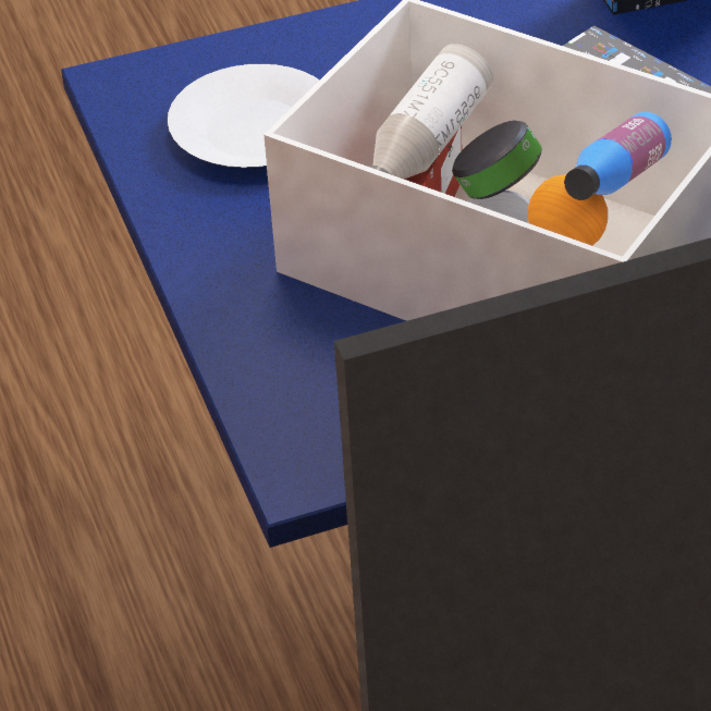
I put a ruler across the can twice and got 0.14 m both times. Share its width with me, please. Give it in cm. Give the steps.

Real size ≈ 14.0 cm, as given
Answer: 14.0 cm
